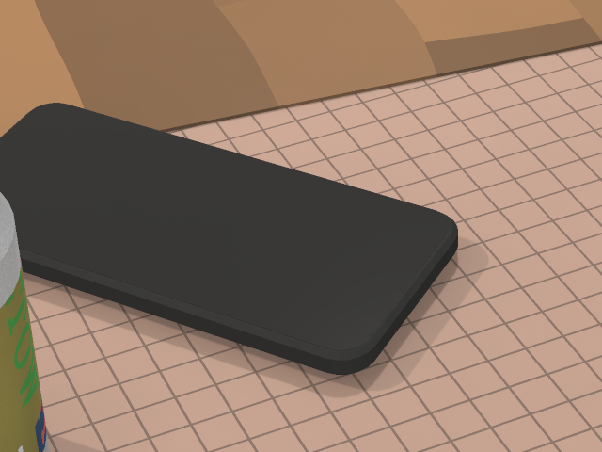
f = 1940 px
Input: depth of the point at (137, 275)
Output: around 54.1 centimeters
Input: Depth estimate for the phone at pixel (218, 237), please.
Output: around 55.3 centimeters
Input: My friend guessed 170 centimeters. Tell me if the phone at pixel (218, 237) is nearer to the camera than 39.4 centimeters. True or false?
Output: false
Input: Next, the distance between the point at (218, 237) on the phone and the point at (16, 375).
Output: around 11.4 centimeters
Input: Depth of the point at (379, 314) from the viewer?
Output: around 52.4 centimeters
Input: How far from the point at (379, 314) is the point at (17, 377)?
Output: around 11.3 centimeters
